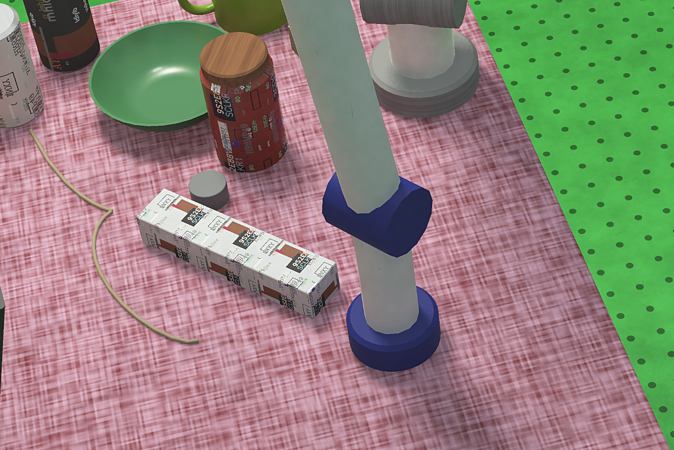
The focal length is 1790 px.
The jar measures 0.07 m across.
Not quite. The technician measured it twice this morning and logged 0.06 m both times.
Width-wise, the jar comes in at 0.06 m.
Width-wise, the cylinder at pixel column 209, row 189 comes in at 0.03 m.
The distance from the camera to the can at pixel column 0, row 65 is 1.54 m.
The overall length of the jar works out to 0.12 m.
